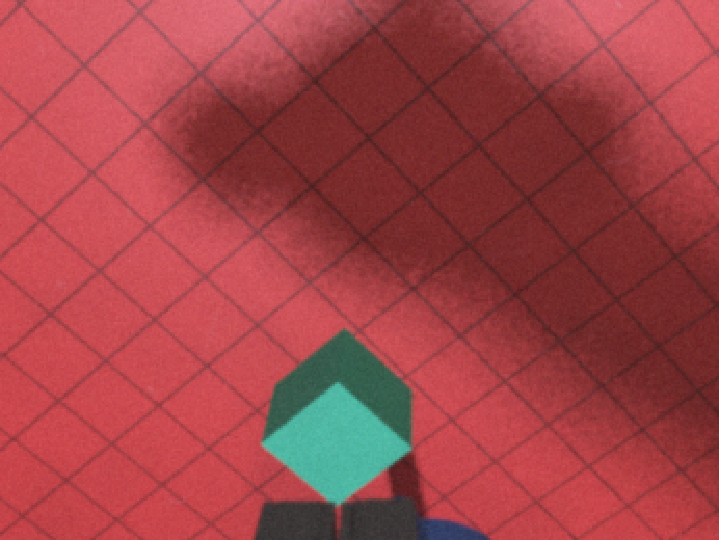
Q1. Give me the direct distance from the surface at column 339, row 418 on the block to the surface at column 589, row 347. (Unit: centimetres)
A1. 8.5

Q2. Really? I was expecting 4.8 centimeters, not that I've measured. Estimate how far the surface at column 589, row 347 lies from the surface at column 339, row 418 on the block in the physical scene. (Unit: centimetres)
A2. 8.5

